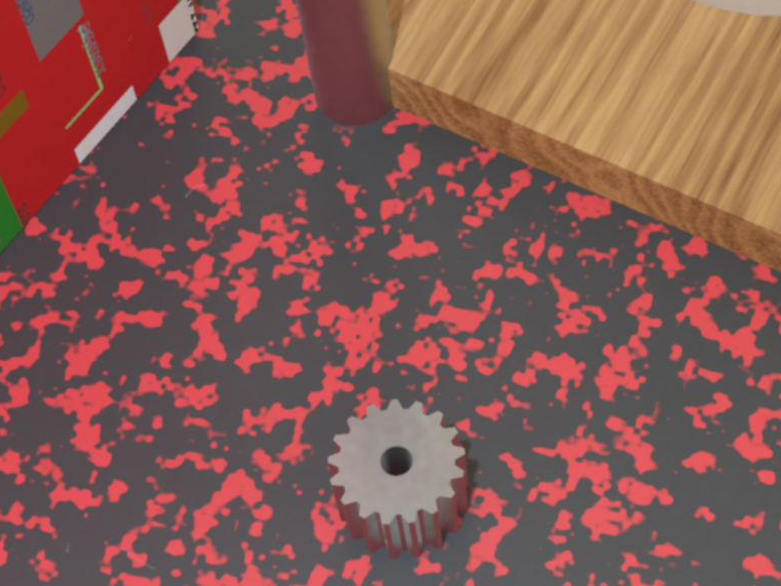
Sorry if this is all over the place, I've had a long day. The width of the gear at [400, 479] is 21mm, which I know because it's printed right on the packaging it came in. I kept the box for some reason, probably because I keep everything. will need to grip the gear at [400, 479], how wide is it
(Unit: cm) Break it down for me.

Real span = 2.1 cm (given)
There's nothing to calculate: the width is 2.1 cm.
